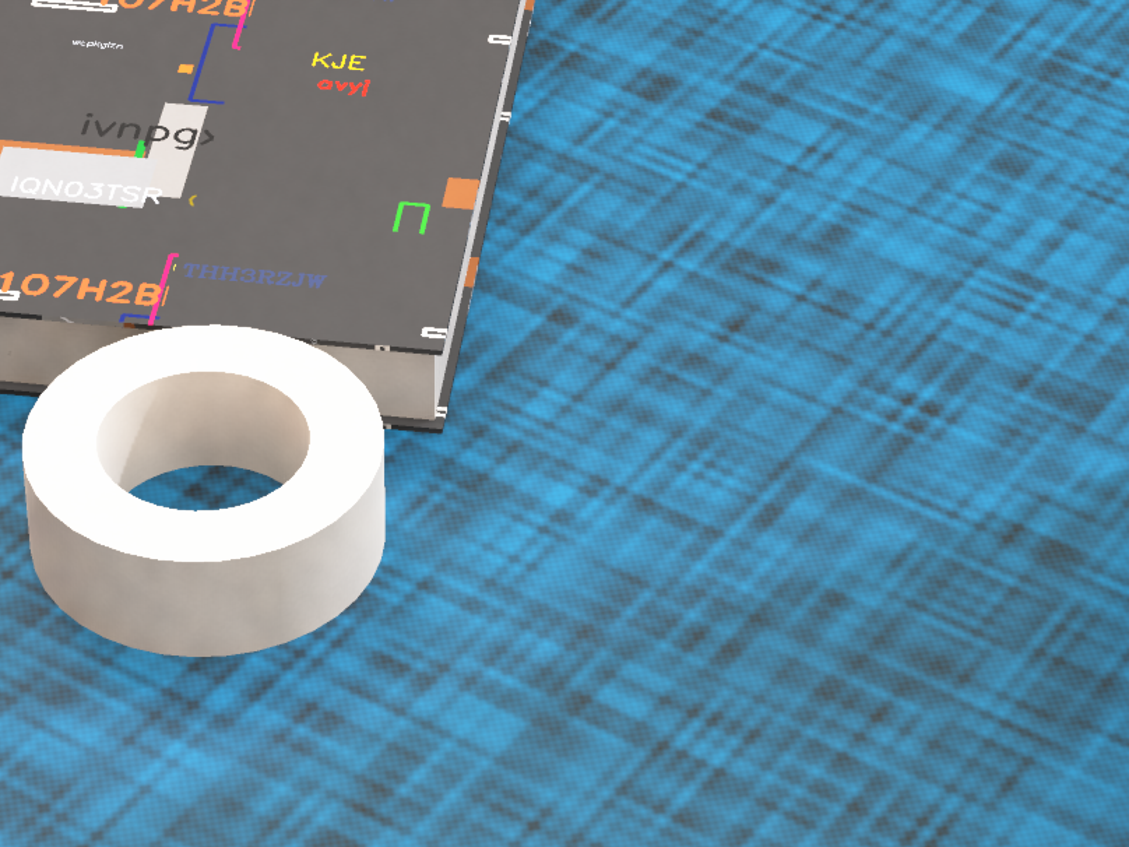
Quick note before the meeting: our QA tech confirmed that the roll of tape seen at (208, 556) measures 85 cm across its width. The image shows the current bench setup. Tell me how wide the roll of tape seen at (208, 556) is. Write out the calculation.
85 cm can't be right, so I'll go by the picture.
Distance: about 63.0 cm
Edges: (26, 494), (384, 488)
Span in pixels = sqrt((384 - 26)^2 + (494 - 488)^2) = 358 px
Focal length: about 4270 px
Real span = distance * span in pixels / focal length = 63.0 * 358 / 4270 = 5.3 cm
